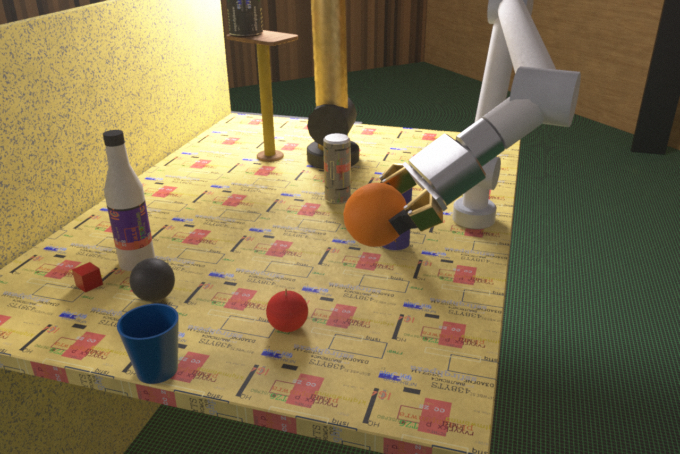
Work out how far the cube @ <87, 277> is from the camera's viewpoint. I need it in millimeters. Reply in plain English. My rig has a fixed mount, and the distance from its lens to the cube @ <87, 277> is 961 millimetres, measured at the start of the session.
961 millimetres, as you mentioned.

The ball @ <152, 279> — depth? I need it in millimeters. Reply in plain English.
Depth: 905 millimetres.

